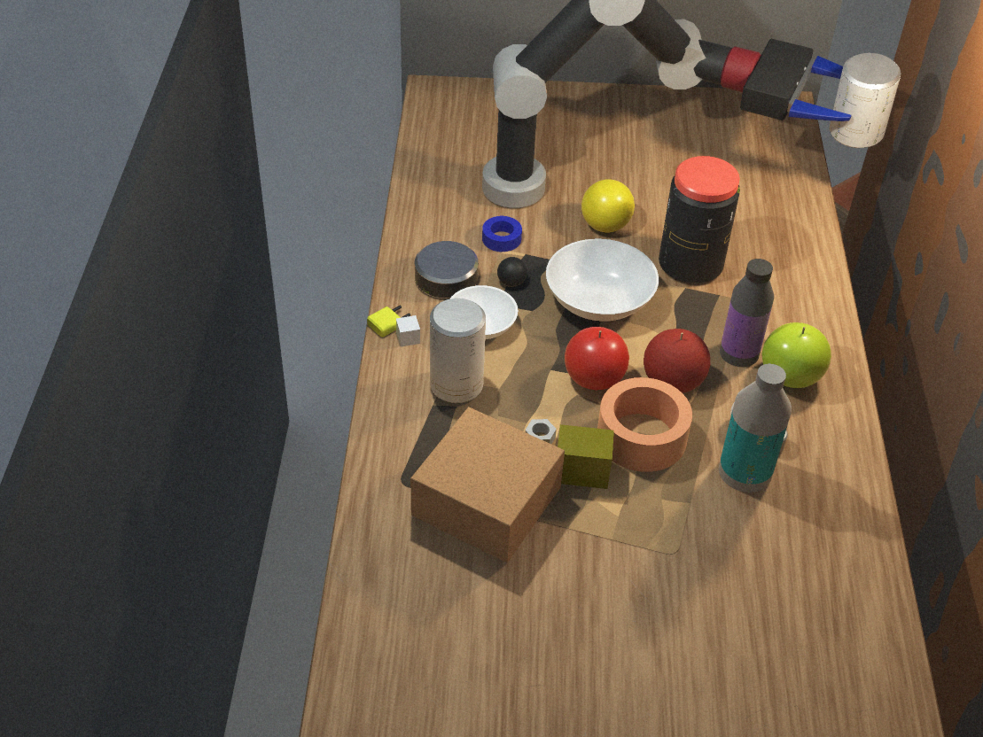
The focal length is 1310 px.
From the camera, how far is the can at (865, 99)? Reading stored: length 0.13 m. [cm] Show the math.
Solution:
Real size ≈ 13.0 cm, as given
Edges: (852, 147), (876, 53)
Size in pixels = √((876 - 852)² + (147 - 53)²) = 97 px
Depth = focal length × real size / size in pixels = 1310 × 13.0 / 97 = 175.6 cm
